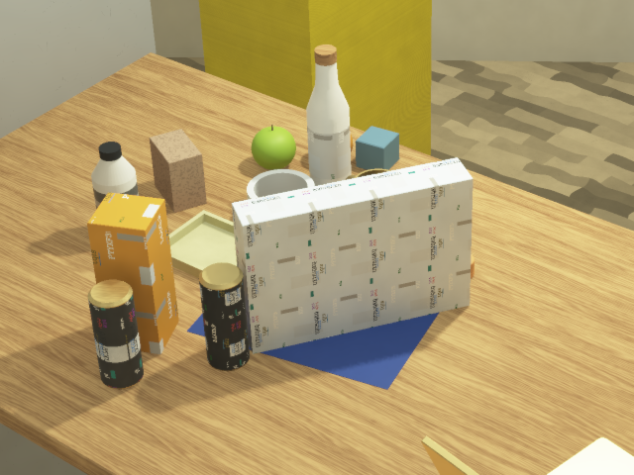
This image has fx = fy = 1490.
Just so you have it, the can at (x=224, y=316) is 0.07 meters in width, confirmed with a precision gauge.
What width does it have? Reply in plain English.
The width of the can at (x=224, y=316) is 0.07 meters.
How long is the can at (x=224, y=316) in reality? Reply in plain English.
The longest visible dimension of the can at (x=224, y=316) is 0.19 meters.
